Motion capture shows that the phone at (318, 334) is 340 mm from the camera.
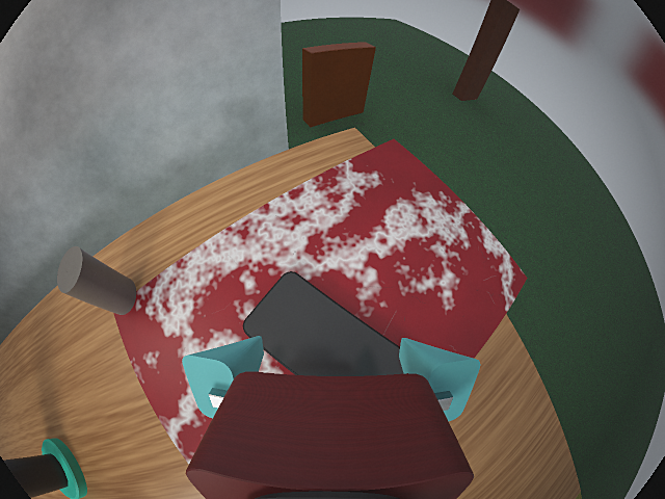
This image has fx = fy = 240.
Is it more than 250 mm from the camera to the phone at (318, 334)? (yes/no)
Yes

